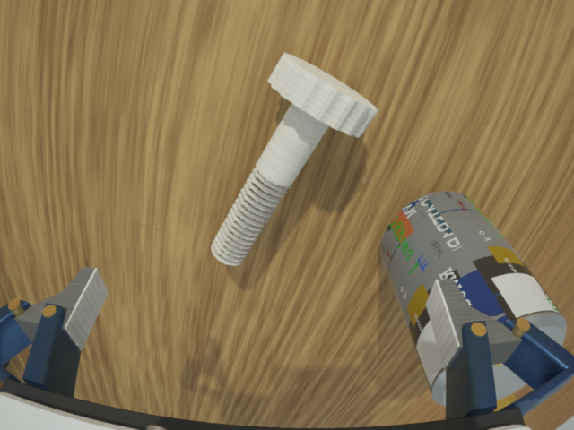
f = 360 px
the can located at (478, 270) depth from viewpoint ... 14.7 cm.
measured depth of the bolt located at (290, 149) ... 15.4 cm.
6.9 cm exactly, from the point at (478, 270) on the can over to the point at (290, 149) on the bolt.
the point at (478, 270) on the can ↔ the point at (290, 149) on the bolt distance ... 6.9 cm.
